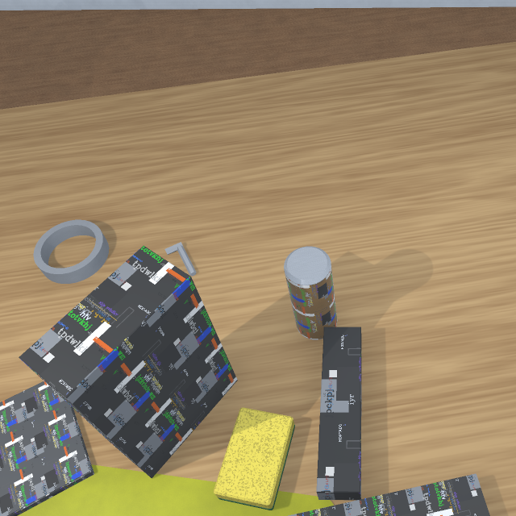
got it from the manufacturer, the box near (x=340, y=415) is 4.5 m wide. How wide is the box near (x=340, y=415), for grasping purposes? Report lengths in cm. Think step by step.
4.5 m can't be right, so I'll go by the picture.
Distance from the camera ≈ 66.1 cm
Edge pixels: (320, 413), (360, 413)
Apparent size = 360 − 320 = 40 px
Focal length ≈ 600 px
Physical size = distance from the camera × apparent size / focal length = 66.1 × 40 / 600 = 4.4 cm
